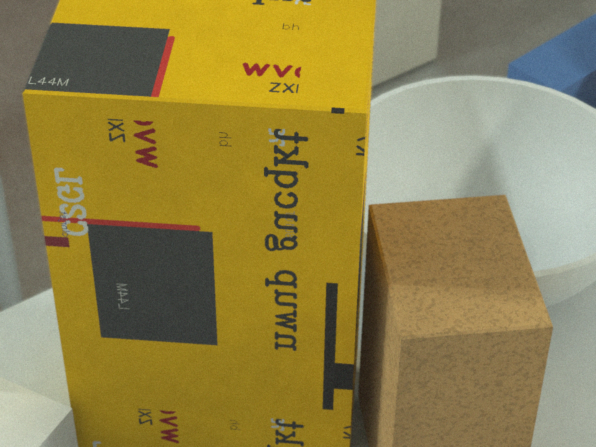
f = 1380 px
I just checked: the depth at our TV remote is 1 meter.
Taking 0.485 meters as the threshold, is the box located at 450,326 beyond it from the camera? no
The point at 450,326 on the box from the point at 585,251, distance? approximately 0.165 meters
